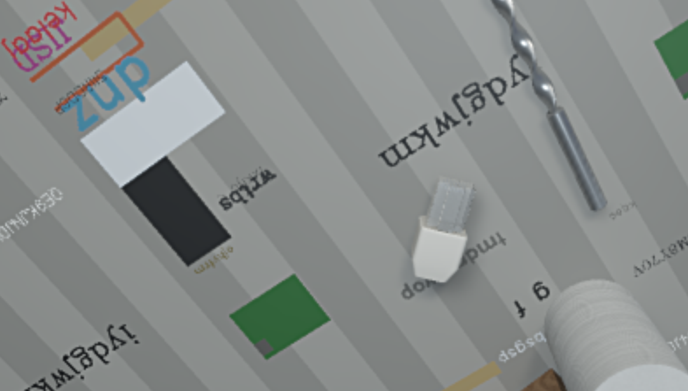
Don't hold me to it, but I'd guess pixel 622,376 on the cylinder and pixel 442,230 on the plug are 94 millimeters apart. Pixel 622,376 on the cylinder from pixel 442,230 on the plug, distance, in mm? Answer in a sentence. I get 69 millimeters.
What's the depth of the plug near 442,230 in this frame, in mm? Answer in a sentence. It's roughly 234 millimeters from the lens.
